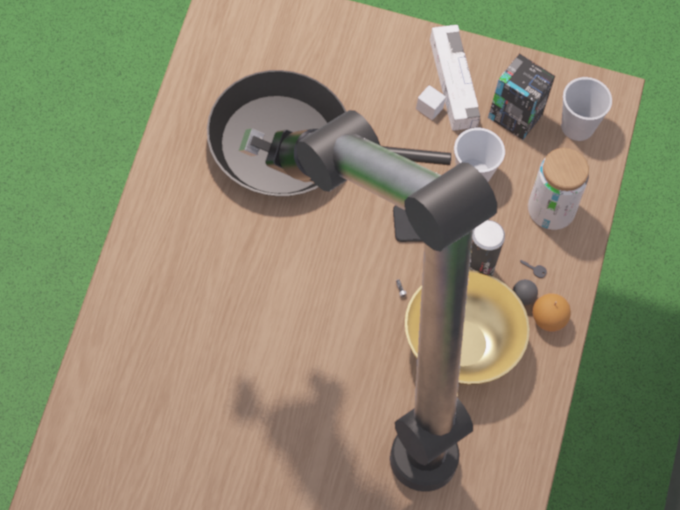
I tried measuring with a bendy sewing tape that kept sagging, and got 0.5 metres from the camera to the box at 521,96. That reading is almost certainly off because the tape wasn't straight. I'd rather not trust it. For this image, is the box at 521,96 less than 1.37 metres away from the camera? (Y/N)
N
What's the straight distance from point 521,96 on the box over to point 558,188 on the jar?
about 0.19 metres
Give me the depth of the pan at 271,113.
about 3.59 metres
